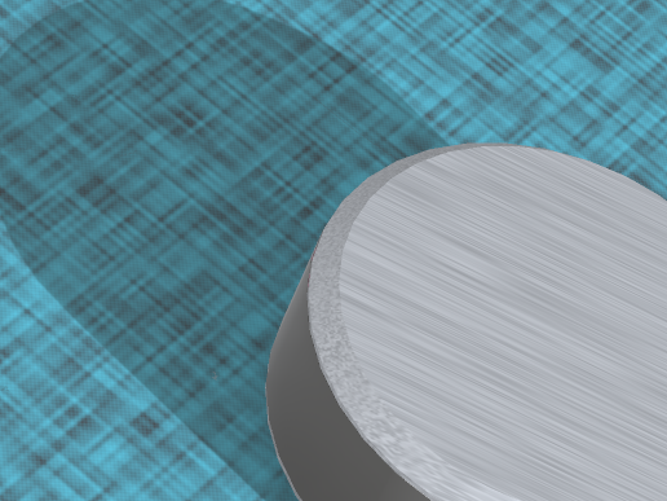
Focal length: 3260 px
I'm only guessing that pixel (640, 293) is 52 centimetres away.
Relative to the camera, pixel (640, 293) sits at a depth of 55 centimetres.
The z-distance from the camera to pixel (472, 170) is 56 centimetres.
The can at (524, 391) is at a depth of 53 centimetres.
